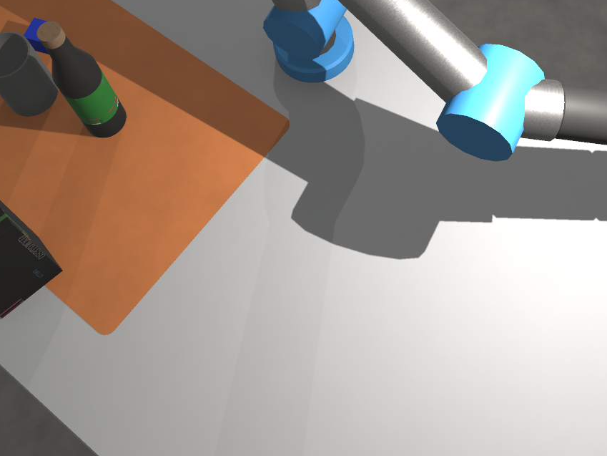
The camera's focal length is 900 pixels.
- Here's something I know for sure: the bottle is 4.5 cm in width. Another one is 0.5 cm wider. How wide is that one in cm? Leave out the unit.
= 5
